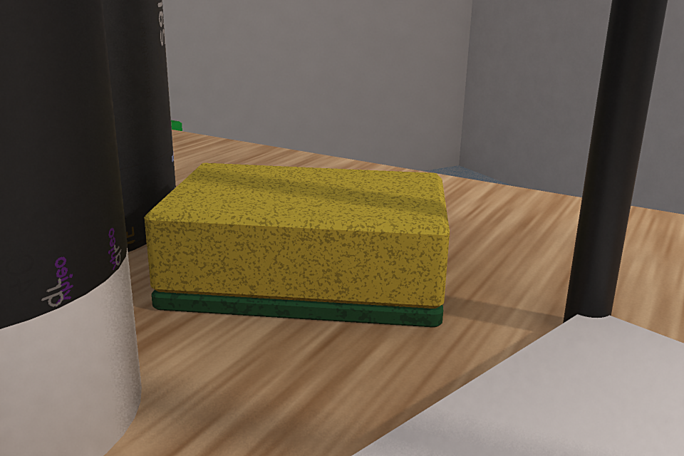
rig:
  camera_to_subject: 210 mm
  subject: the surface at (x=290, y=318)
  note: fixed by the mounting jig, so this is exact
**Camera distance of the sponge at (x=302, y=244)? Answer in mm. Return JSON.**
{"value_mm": 200}

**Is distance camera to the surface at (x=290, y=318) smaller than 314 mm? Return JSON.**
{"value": true}

